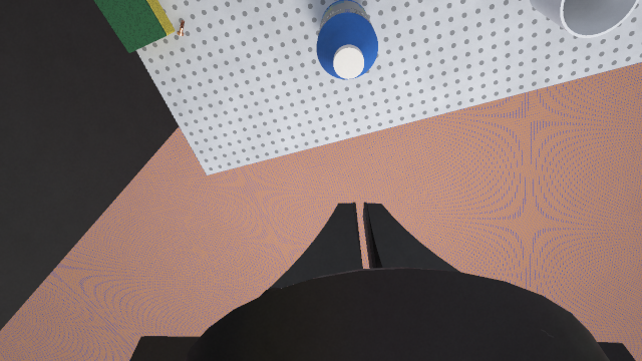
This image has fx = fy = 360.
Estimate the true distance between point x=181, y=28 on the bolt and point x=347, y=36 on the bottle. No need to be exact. About 29 cm
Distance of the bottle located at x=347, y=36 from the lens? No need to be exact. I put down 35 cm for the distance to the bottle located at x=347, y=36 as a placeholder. About 37 cm
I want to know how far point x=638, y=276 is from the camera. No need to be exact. About 177 cm
